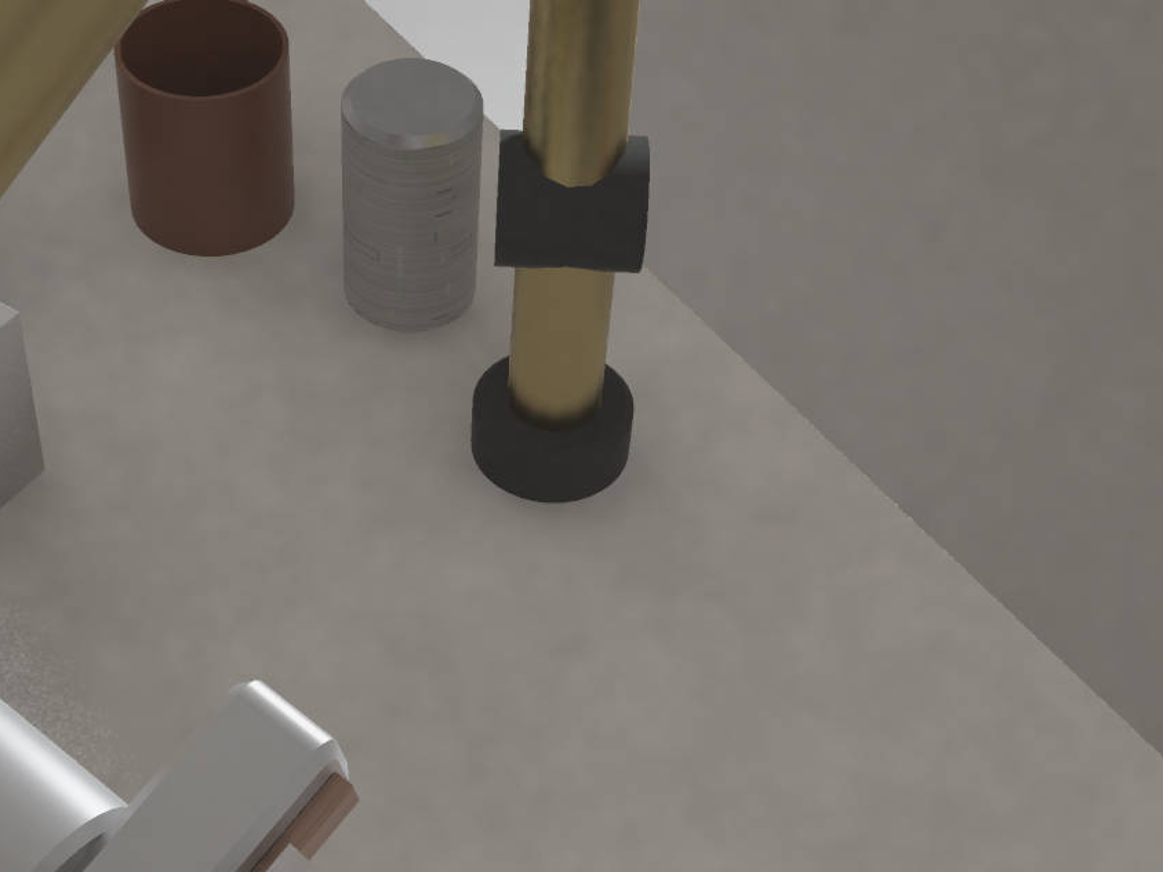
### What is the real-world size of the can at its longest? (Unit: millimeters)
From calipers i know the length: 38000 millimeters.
Roughly 133 millimeters. The 38000 millimeters figure must have the wrong number or unit.

